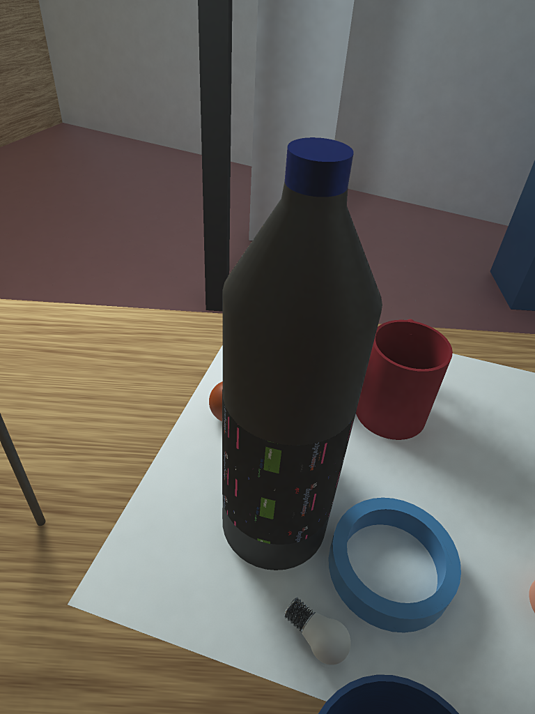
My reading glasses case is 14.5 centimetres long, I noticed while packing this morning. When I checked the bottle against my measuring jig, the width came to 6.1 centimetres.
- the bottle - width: 6.1 centimetres.
